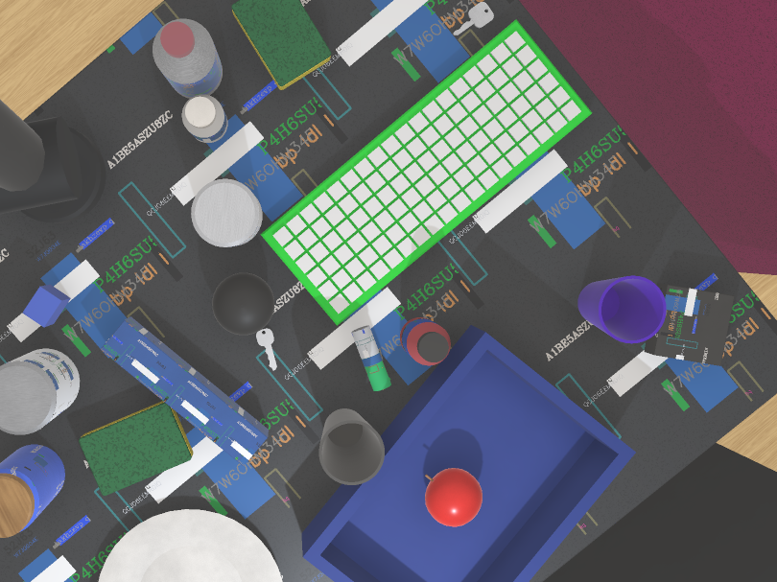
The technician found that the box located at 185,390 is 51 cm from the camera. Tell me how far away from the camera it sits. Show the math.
Distance from the camera = 51.0 cm, as given
No estimate is needed, so the answer is 51.0 cm.
